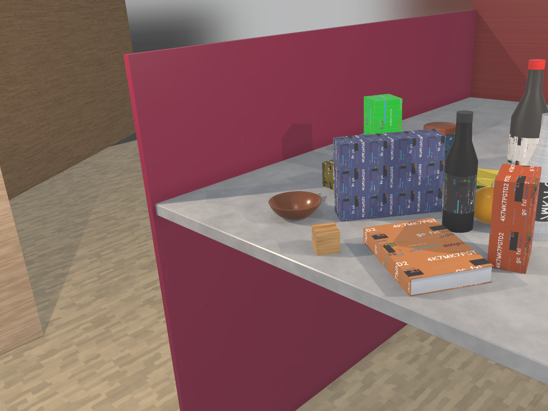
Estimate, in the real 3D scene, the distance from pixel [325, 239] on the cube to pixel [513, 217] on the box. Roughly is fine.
0.32 metres

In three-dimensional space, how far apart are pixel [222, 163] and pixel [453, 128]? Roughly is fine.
0.58 metres

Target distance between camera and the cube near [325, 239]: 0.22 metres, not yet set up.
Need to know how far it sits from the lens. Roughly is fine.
0.99 metres

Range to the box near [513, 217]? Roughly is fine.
0.87 metres

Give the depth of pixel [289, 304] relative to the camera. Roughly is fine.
1.75 metres

